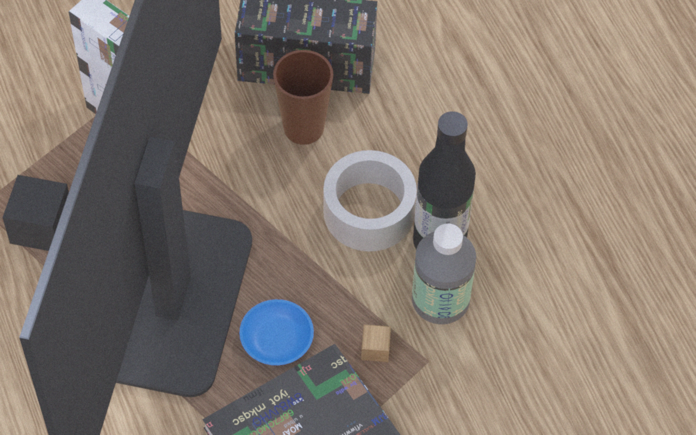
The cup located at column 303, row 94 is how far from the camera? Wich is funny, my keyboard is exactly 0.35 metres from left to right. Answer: 2.12 metres
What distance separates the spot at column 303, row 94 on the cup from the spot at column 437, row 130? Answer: 0.29 metres
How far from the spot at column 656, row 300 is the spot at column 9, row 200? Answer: 0.72 metres
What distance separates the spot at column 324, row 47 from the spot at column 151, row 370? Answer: 0.42 metres
